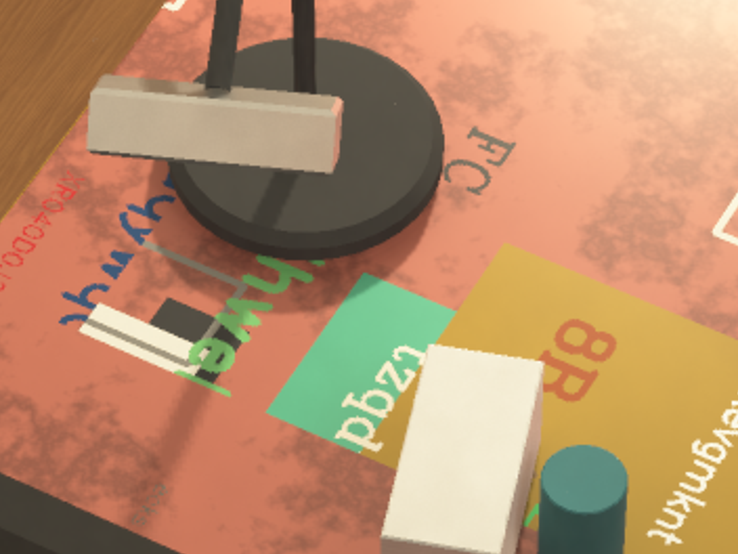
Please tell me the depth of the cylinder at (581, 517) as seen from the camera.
2.42 metres
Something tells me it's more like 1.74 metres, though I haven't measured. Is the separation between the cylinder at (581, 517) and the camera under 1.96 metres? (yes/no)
no
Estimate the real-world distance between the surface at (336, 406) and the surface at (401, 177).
0.11 metres
